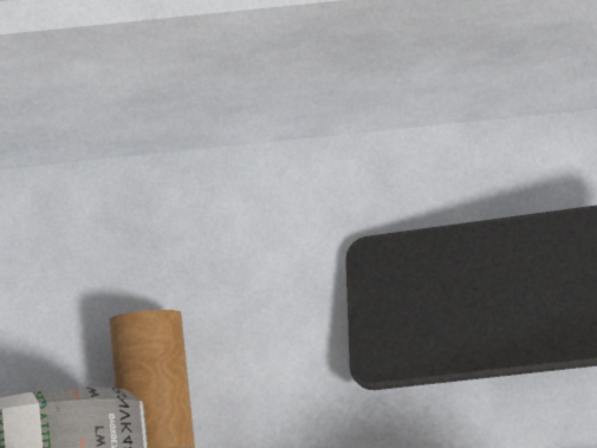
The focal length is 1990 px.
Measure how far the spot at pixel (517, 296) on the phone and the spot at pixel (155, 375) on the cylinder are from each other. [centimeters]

Around 16.9 centimeters.

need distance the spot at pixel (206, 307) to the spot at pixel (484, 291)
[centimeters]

Roughly 13.2 centimeters in a straight line.

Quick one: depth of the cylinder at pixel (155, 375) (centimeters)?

Its depth is about 90.2 centimeters.

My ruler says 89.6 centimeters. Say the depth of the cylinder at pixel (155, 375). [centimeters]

89.6 centimeters from the camera.

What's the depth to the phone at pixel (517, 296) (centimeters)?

The depth is 90.4 centimeters.

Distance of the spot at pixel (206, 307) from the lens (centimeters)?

93.7 centimeters.

